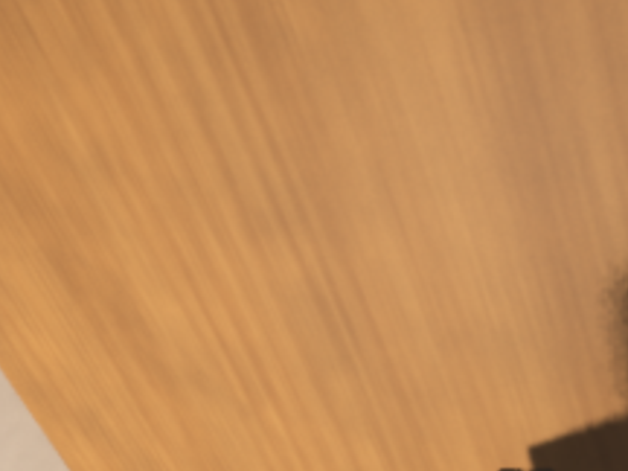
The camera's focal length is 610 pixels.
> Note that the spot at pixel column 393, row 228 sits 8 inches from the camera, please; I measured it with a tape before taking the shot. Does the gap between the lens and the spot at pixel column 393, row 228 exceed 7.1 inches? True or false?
True
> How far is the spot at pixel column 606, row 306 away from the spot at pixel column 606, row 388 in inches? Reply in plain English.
Straight-line distance, the spot at pixel column 606, row 306 to the spot at pixel column 606, row 388: 1.1 inches.
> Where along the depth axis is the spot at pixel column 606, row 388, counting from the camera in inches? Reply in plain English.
Seen from the camera, the spot at pixel column 606, row 388 lies at a depth of 6.5 inches.
